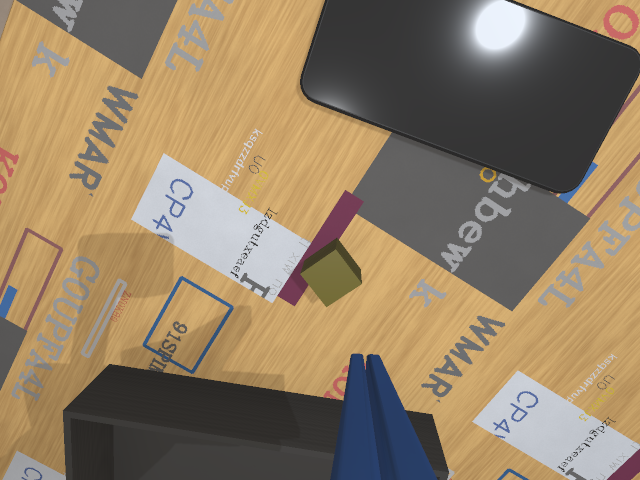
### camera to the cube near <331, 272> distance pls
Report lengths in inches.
It's roughly 8.9 inches from the lens.

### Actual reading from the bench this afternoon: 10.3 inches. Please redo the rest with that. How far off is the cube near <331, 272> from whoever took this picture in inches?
10.3 inches from the camera.

